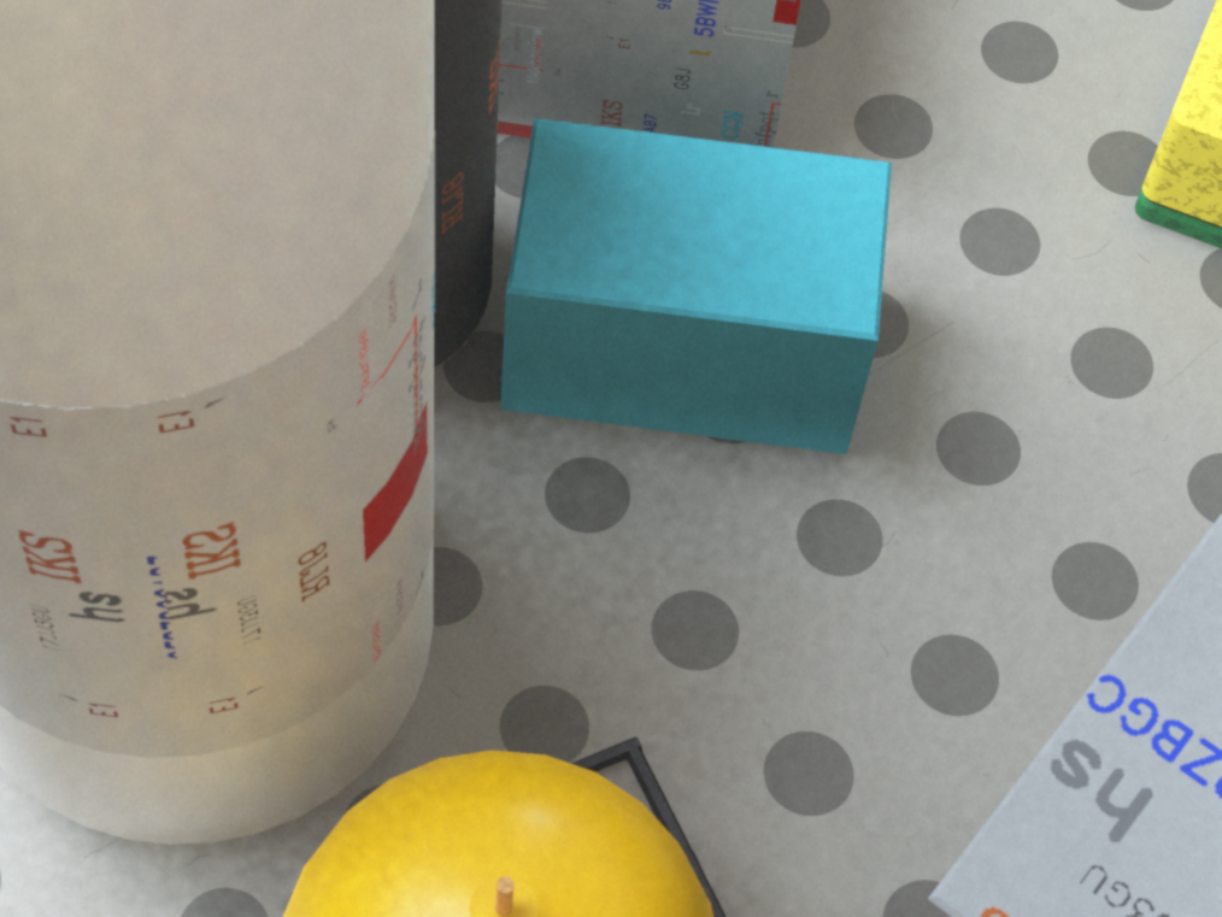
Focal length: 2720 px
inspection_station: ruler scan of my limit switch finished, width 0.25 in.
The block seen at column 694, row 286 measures 2.6 in across.
